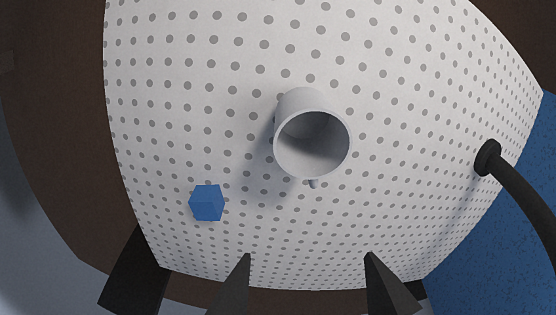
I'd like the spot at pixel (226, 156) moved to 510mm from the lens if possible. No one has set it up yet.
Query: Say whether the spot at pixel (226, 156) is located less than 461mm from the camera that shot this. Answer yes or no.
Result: yes
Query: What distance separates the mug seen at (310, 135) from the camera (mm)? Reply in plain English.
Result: 276mm or so.
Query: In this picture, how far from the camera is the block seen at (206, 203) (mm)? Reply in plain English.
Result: 292mm from the camera.
